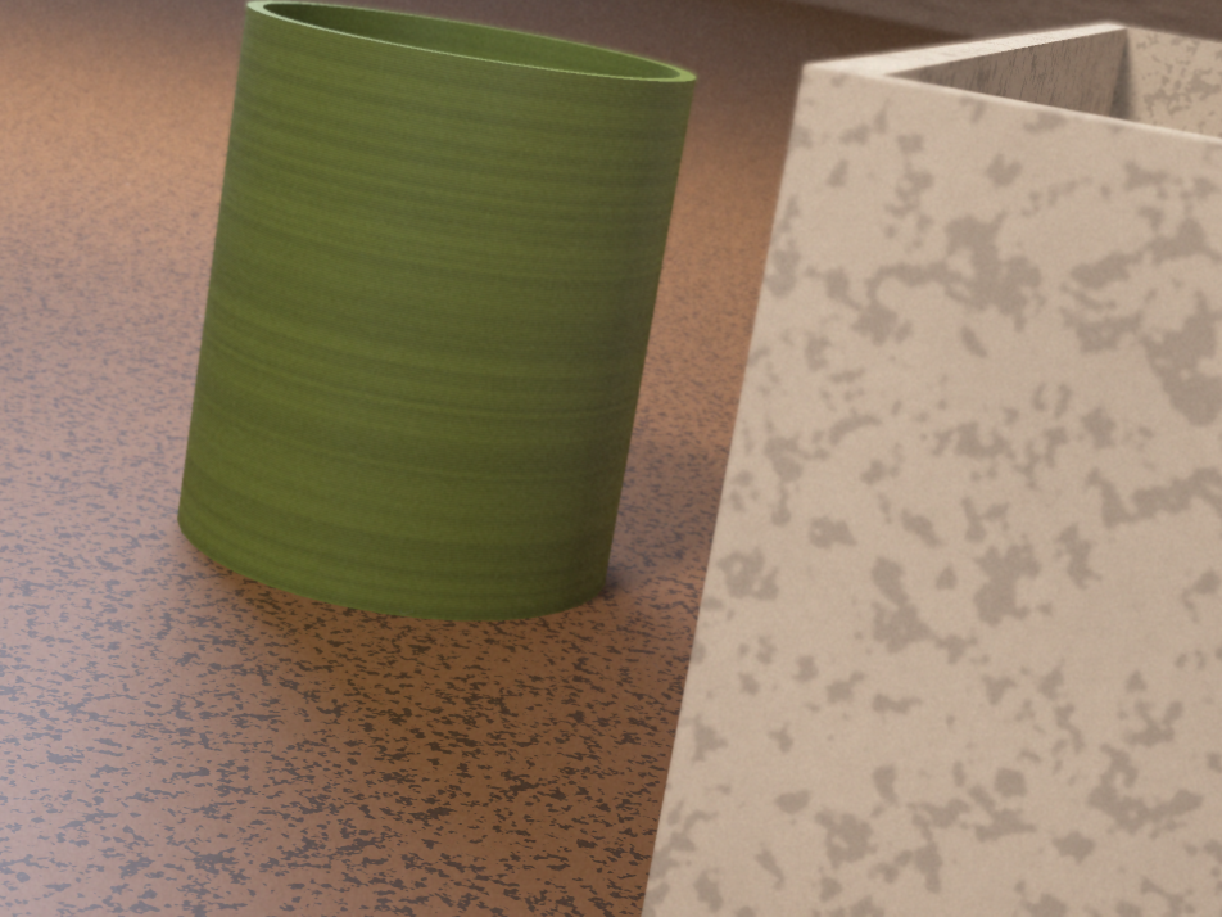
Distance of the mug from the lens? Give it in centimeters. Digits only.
37
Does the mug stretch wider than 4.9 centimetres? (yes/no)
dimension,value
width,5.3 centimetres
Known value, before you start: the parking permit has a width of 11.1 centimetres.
Yes
